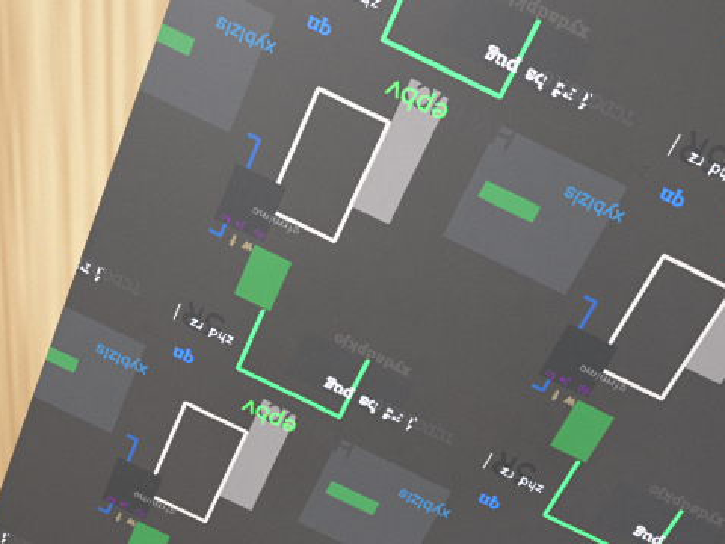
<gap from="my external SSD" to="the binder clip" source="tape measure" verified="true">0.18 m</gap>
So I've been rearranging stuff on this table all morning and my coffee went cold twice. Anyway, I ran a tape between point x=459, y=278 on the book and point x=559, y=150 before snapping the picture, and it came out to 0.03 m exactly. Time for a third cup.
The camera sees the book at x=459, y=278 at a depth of 0.13 m.
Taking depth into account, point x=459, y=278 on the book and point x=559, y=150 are 0.03 m apart.
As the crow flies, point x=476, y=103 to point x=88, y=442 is 0.11 m.
